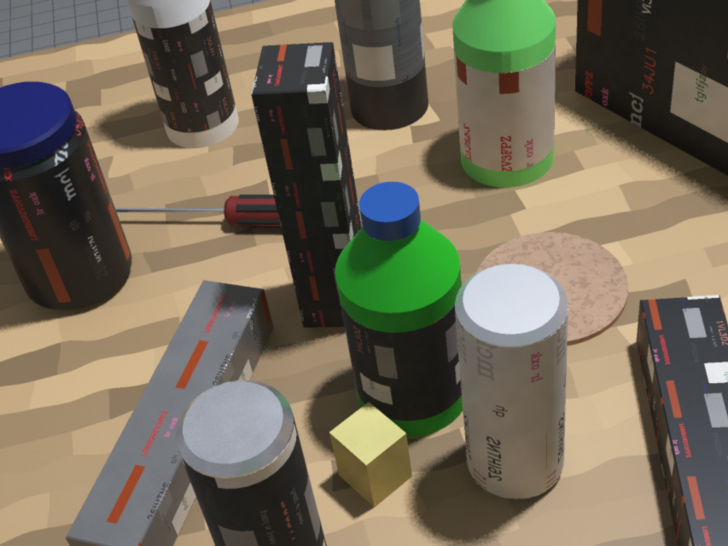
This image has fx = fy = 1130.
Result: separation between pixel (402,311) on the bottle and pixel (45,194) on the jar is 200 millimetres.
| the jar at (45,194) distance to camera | 554 millimetres |
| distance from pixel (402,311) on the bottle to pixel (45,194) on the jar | 200 millimetres |
